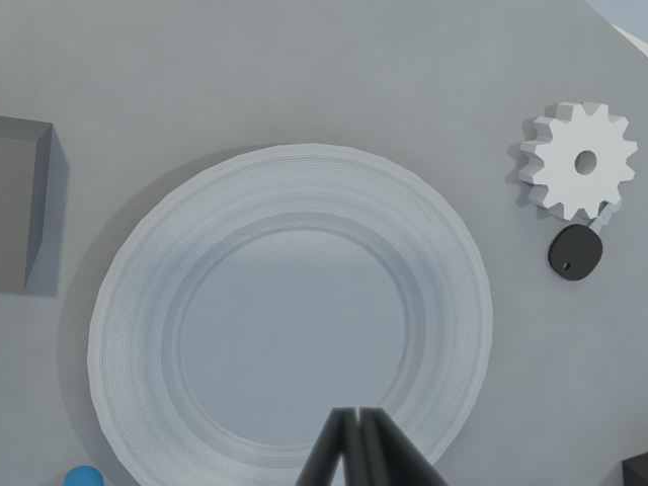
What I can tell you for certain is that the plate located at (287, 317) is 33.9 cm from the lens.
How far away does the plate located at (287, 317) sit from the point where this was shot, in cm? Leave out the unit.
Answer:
33.9
